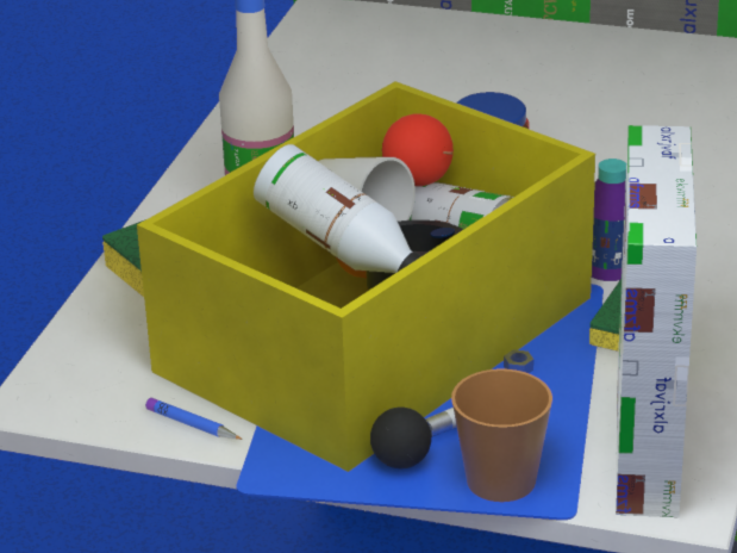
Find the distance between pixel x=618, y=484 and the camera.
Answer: 6.1ft
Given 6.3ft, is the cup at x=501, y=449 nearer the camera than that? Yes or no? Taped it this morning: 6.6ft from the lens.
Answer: No
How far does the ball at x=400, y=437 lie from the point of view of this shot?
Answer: 6.8ft
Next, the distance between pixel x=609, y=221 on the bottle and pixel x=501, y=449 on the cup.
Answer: 1.4ft
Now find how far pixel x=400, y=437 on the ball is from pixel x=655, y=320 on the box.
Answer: 1ft
